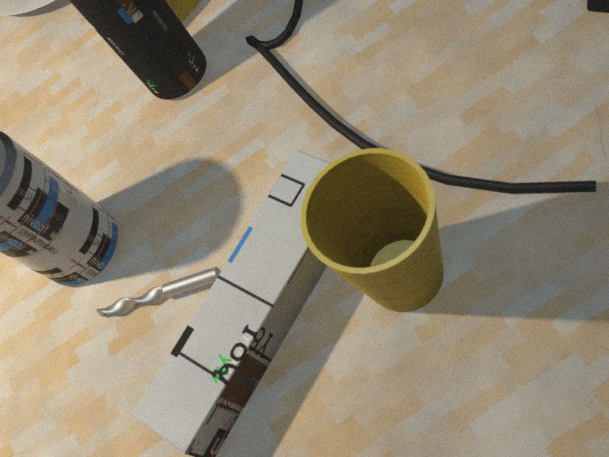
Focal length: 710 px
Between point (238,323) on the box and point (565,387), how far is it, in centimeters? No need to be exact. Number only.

19

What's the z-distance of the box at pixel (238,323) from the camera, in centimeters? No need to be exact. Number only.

43

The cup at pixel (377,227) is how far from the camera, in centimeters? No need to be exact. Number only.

44

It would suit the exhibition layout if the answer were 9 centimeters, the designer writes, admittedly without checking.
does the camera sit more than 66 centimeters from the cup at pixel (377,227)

no

